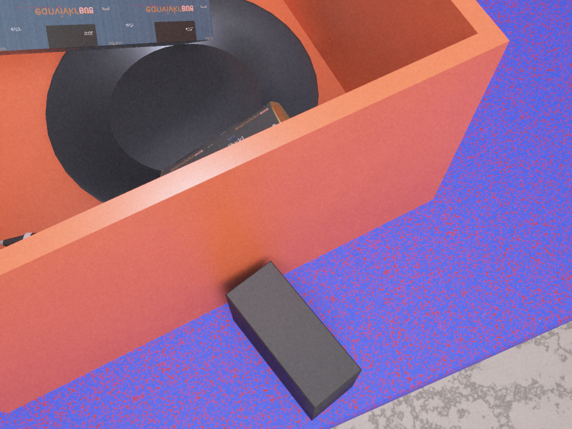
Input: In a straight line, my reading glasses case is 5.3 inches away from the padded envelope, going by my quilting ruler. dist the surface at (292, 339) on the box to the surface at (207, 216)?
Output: 4.9 inches
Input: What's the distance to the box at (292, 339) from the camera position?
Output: 17.7 inches
